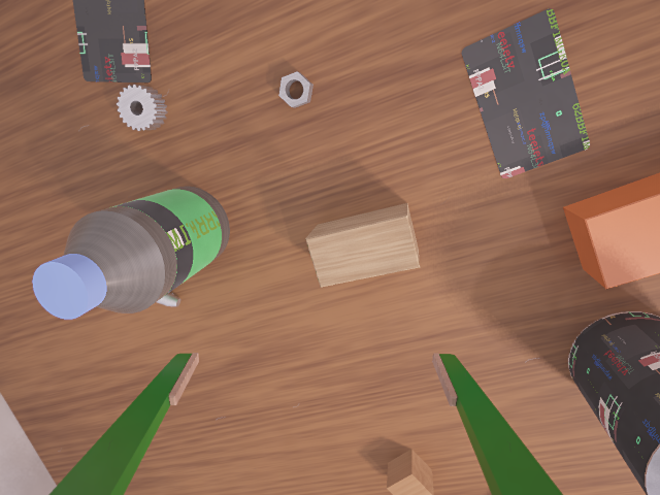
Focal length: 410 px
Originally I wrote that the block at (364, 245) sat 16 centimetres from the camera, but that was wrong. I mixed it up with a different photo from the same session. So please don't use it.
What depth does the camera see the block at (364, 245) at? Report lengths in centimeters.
25.9 centimeters
